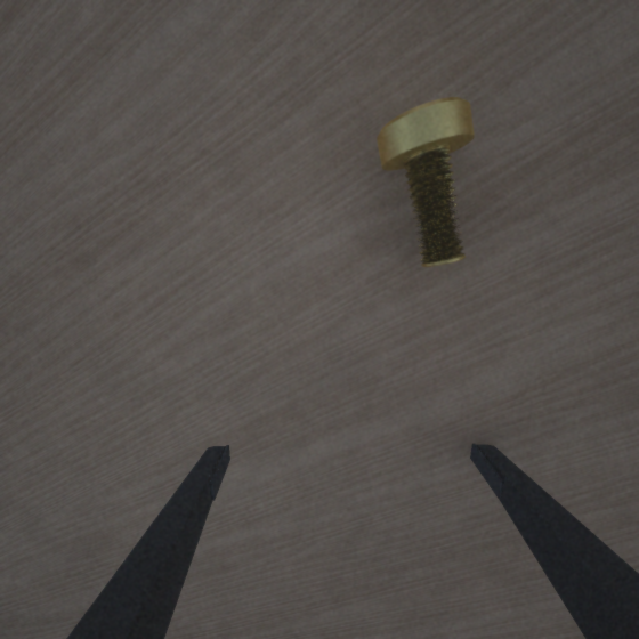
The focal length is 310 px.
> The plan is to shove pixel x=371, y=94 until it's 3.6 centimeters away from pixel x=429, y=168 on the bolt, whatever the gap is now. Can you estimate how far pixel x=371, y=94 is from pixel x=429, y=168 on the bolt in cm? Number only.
2.6
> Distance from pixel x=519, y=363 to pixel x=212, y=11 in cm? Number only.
11.9
